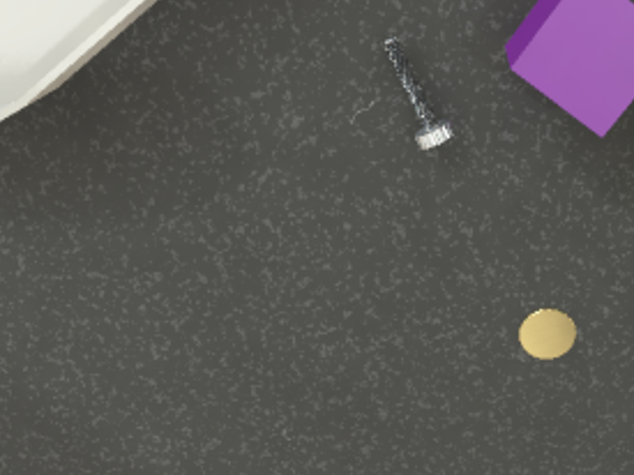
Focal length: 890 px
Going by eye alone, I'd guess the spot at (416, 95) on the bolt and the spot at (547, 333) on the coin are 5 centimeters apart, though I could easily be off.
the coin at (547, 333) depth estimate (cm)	36.9
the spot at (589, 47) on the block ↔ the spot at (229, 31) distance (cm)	13.3
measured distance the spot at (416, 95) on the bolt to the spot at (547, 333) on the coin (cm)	11.7
